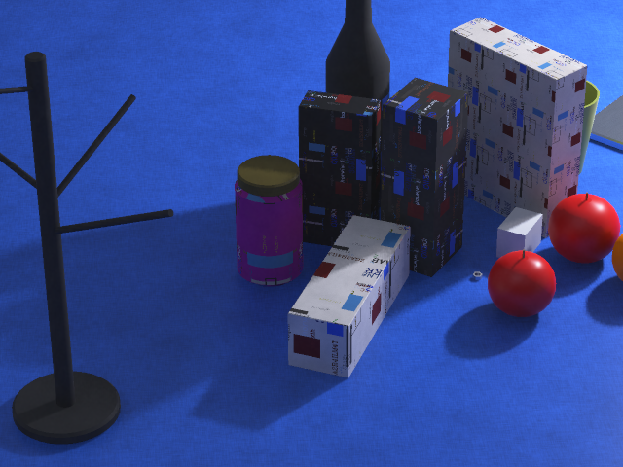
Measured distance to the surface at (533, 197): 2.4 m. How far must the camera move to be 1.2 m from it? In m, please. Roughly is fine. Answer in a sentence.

It works out to 1.2 m.

